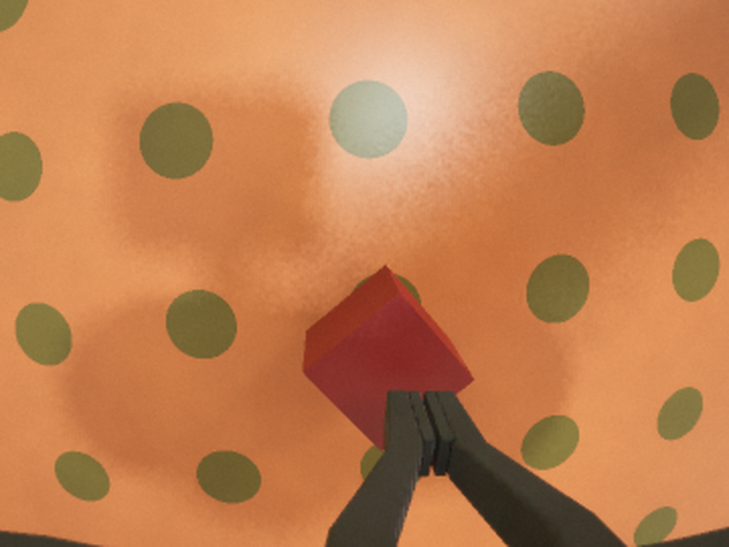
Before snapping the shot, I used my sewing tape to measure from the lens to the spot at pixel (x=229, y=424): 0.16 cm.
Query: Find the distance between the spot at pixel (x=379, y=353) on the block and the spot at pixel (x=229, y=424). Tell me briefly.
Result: Roughly 0.063 m.
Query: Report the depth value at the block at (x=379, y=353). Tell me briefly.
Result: Estimated at 0.13 m.
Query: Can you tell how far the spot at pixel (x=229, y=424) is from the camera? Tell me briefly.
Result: 0.16 cm can't be right. It looks like about 0.164 m.
